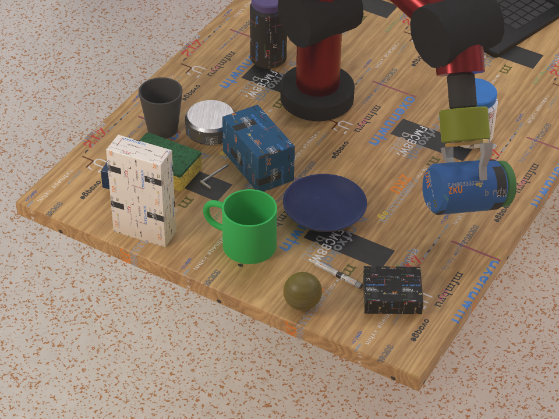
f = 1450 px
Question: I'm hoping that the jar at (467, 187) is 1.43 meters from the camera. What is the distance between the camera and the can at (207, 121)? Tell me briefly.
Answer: 2.38 meters.

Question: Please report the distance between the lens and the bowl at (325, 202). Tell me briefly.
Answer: It's about 2.29 meters away.

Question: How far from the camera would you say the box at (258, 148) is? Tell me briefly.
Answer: Depth: 2.27 meters.

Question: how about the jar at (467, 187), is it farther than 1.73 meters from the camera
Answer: yes

